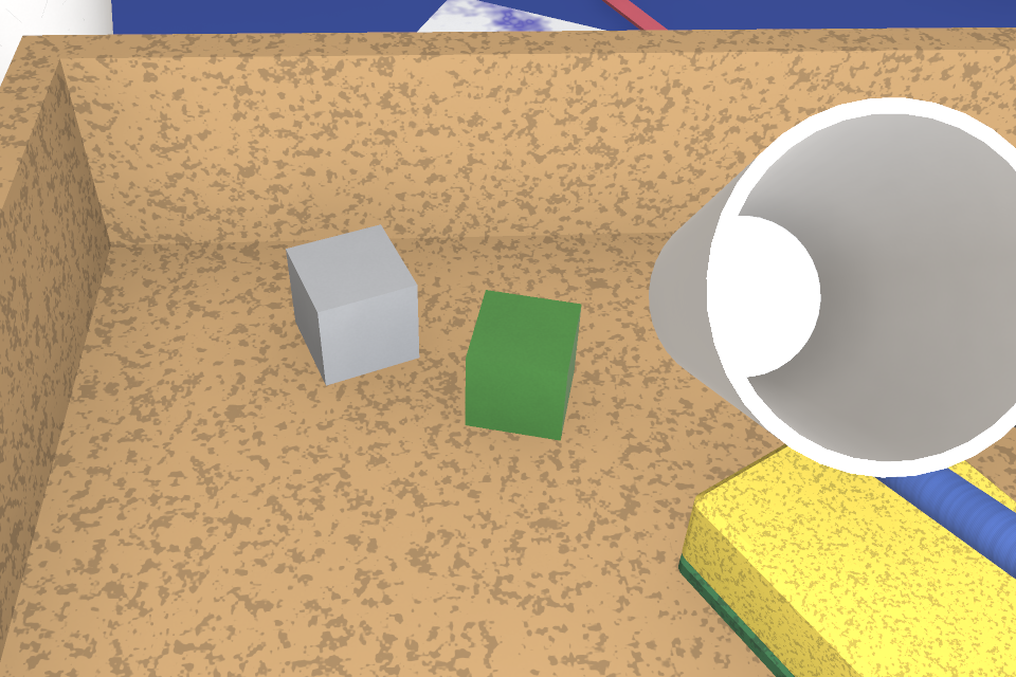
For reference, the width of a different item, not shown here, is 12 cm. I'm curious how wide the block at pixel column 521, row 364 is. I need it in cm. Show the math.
Distance ≈ 31.3 cm
Endpoints: (466, 356), (572, 372)
Span in pixels = √((572 − 466)² + (372 − 356)²) = 107 px
Focal length ≈ 1130 px
Real span = distance × span in pixels / focal length = 31.3 × 107 / 1130 = 3.0 cm
